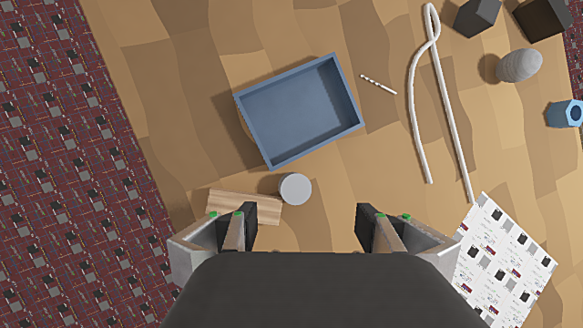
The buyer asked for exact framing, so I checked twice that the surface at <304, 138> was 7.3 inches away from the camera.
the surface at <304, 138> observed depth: 7.3 inches
